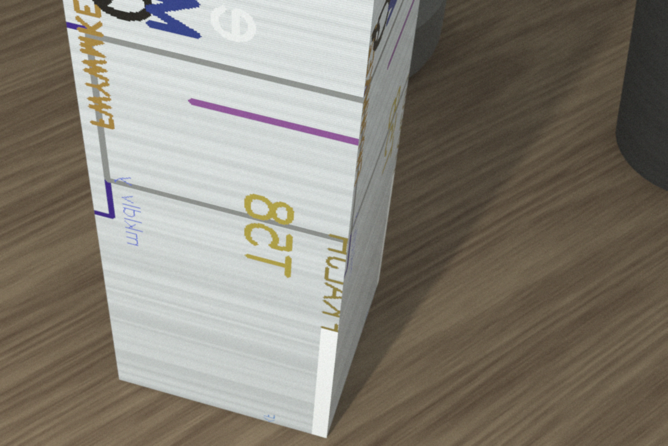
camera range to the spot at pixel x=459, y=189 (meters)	0.46
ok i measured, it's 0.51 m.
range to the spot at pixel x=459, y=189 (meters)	0.51
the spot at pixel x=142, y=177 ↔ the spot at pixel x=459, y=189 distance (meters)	0.204
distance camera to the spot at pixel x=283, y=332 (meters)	0.379
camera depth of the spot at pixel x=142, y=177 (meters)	0.341
